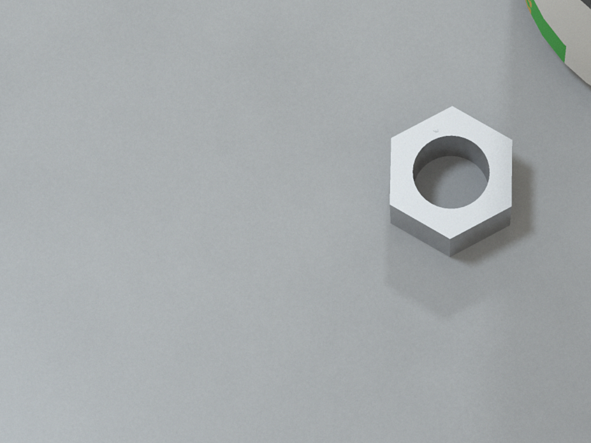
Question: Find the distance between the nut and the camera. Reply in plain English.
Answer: Seen from the camera, the nut lies at a depth of 680 mm.

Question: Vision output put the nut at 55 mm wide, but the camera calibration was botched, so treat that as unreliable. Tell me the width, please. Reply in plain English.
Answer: In reality, the nut is 26 mm wide.

